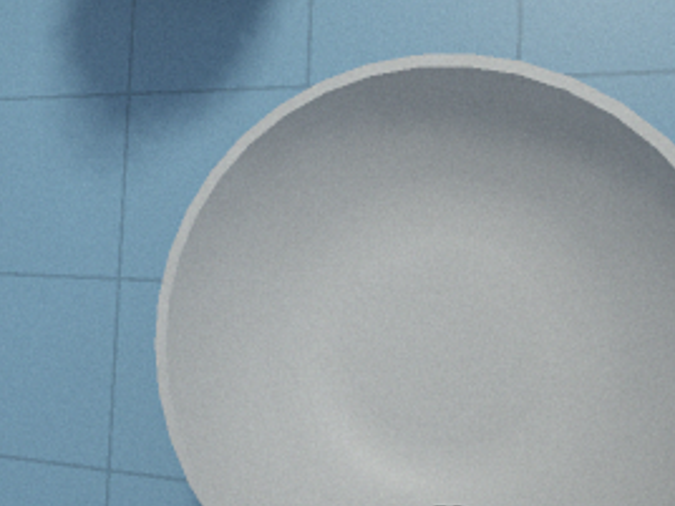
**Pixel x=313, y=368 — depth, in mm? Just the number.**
245

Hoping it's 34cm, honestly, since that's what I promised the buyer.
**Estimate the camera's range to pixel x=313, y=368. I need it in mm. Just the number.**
245

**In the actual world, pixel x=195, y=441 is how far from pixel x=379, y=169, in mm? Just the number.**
86

